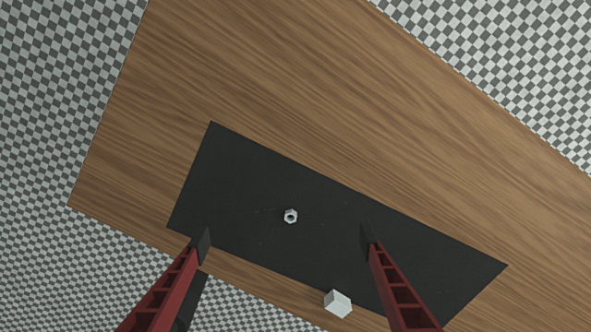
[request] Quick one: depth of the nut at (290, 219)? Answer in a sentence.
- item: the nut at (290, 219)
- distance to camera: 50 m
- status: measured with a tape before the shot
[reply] It looks closer to 50 cm, so I'd double-check that 50 m.
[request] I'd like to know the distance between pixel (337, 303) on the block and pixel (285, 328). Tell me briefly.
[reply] ~135 cm
